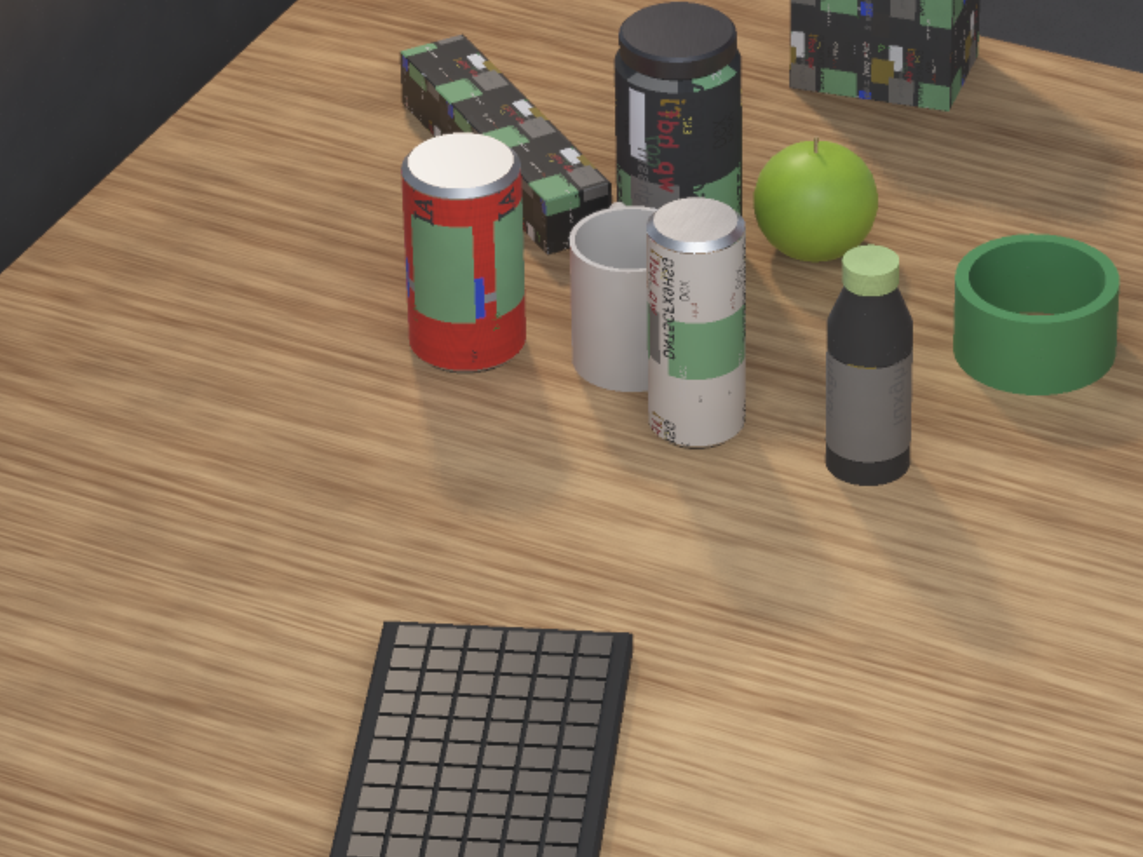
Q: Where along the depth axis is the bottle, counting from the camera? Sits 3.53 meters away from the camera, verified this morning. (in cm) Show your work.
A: Distance from the camera ≈ 353.0 cm, as given
There's nothing to calculate: the depth is 353.0 cm.
